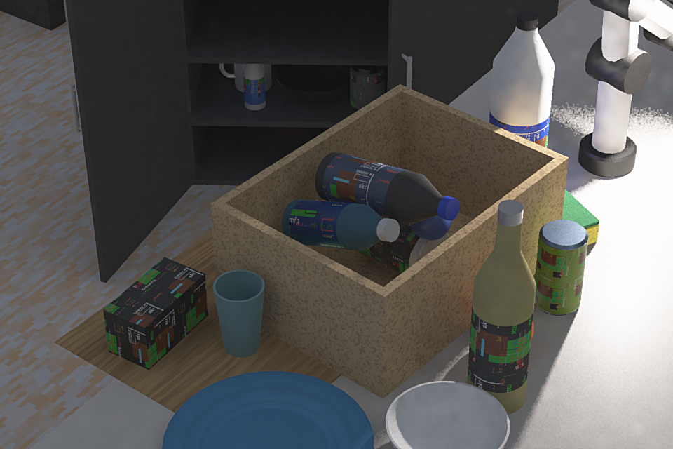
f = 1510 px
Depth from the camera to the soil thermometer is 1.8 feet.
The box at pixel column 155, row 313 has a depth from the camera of 6.5 feet.
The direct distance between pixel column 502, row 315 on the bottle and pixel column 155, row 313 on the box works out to 1.5 feet.
